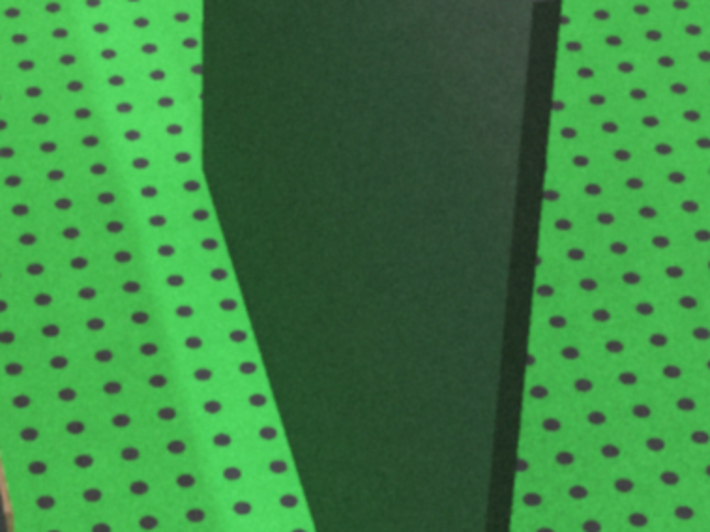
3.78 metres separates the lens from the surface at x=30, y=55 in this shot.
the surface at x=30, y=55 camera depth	3.78 metres
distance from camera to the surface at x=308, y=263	3.11 metres
